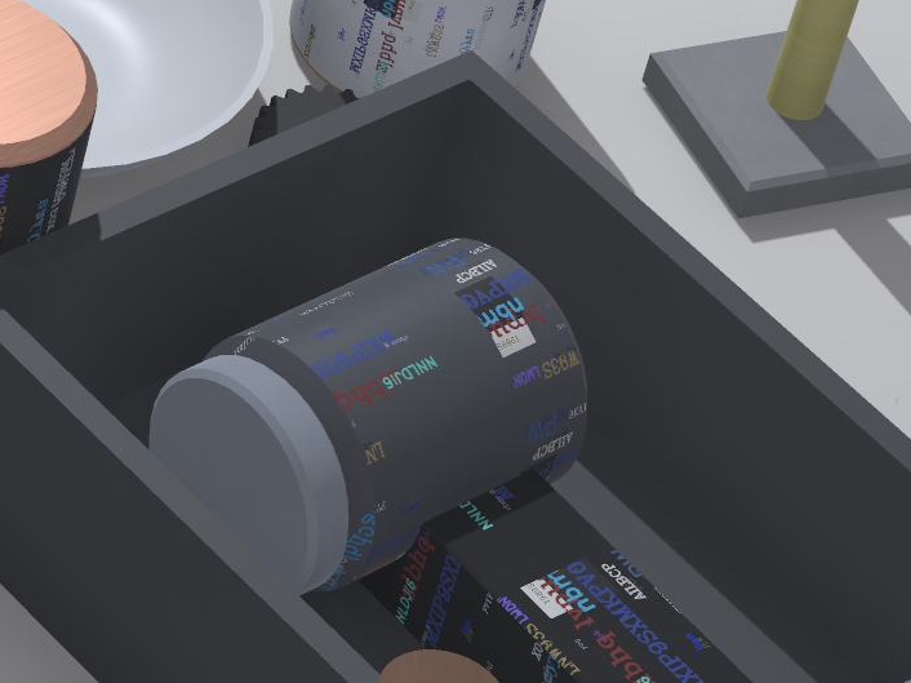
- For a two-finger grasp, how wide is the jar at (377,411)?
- about 0.07 meters
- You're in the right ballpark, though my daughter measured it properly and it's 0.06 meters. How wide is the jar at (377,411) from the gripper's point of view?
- 0.06 meters
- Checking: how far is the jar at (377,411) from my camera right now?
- about 1.53 meters
